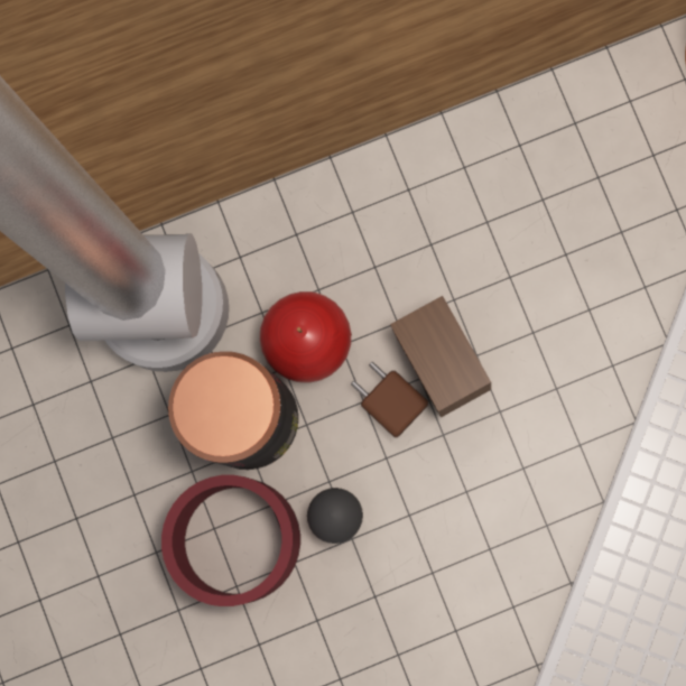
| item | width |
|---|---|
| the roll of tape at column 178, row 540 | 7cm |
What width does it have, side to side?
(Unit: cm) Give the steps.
Actual size = 7.0 cm (from the question)
No estimate is needed, so the answer is 7.0 cm.
